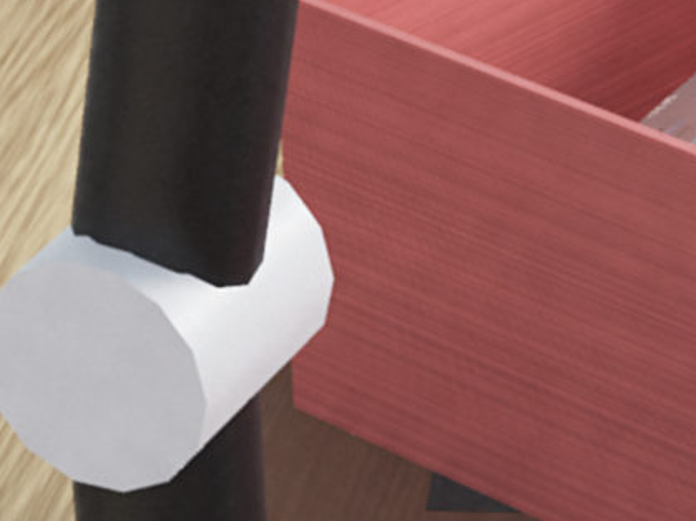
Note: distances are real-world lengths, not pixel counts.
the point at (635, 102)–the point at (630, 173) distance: 27 centimeters
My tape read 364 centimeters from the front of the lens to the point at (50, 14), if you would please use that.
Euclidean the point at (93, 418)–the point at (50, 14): 212 centimeters
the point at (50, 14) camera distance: 364 centimeters
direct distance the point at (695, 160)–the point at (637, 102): 29 centimeters
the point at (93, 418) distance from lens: 154 centimeters
